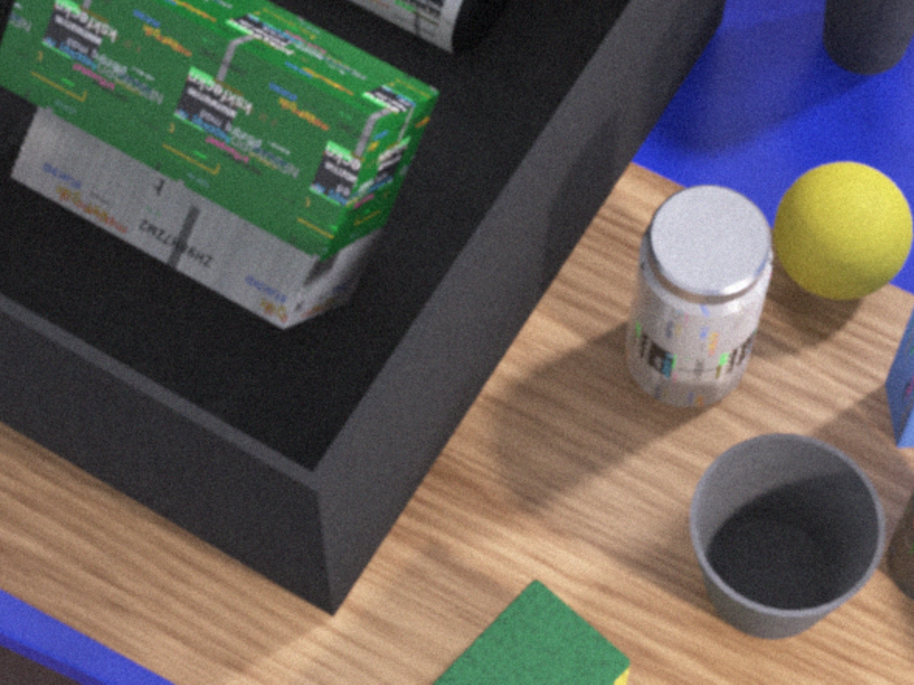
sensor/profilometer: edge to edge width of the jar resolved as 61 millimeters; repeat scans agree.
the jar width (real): 61 millimeters.
